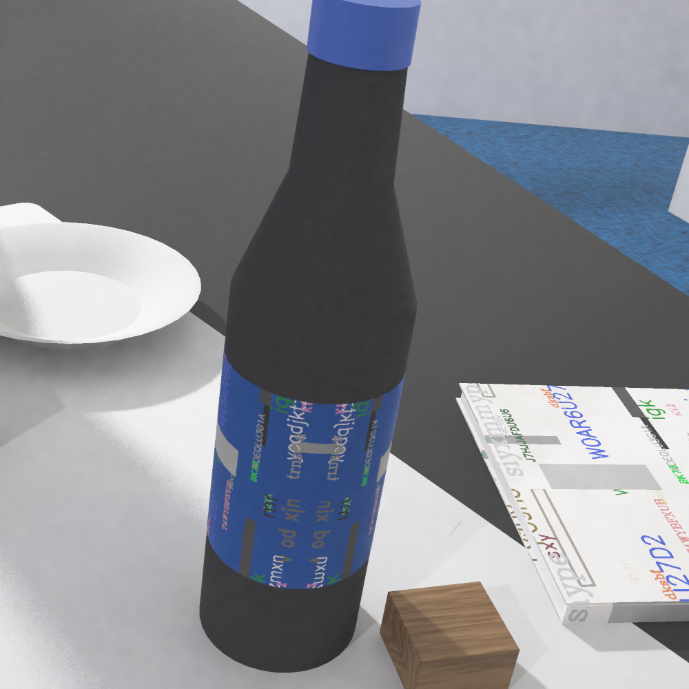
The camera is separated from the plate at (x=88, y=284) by 0.61 metres.
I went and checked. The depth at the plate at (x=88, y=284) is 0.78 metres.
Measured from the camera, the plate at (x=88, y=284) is 0.78 metres away.
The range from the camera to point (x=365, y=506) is 0.46 metres.
